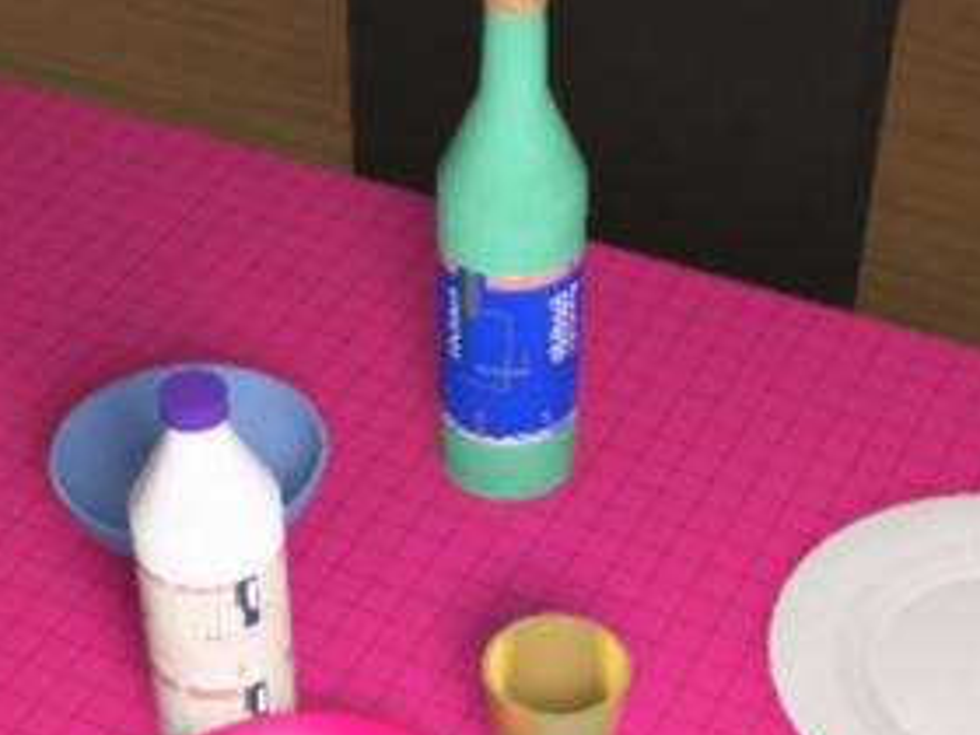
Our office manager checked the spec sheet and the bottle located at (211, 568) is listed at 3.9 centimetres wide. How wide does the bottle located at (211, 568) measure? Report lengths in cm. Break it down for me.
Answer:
Actual span ≈ 3.9 cm (as stated)
So the width is 3.9 cm.
